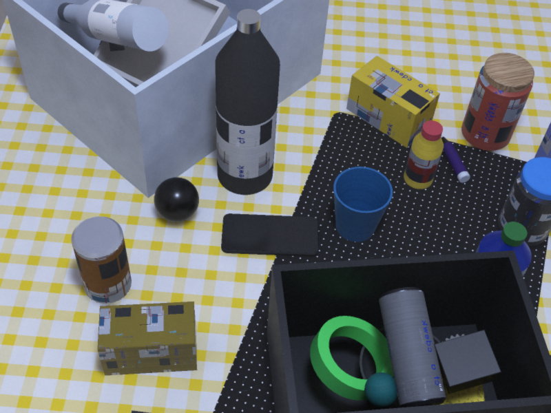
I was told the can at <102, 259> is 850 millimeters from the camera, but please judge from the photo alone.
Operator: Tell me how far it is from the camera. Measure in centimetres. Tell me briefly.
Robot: About 101.5 centimeters.
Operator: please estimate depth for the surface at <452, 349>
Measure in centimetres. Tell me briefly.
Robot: Roughly 91 centimeters from the viewpoint.
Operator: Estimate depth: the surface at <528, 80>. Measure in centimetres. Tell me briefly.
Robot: 120.2 centimeters.
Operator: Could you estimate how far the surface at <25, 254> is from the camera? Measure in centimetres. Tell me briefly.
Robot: Around 114.8 centimeters.
